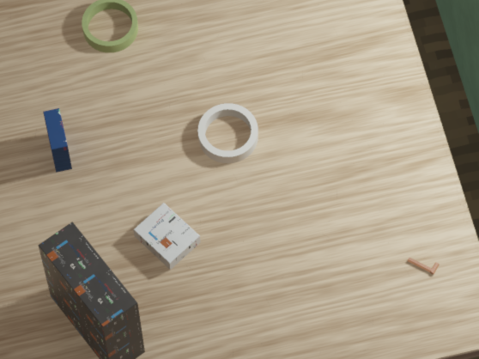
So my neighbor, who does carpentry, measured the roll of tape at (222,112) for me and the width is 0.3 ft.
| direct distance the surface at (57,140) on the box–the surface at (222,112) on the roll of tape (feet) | 0.9 |
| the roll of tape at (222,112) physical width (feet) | 0.3 |
